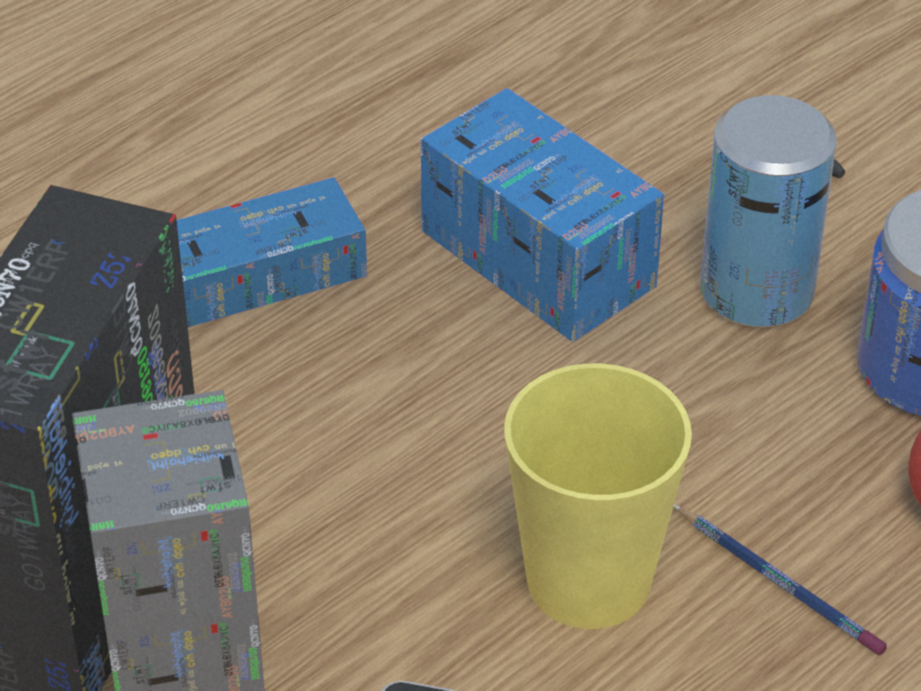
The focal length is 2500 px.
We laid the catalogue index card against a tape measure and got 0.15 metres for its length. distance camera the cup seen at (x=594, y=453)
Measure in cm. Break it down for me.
Real size ≈ 13.3 cm
Edges: (587, 364), (626, 619)
Size in the image = √((626 - 587)² + (619 - 364)²) = 258 px
Depth = focal length · real size / size in the image = 2500 · 13.3 / 258 = 128.9 cm
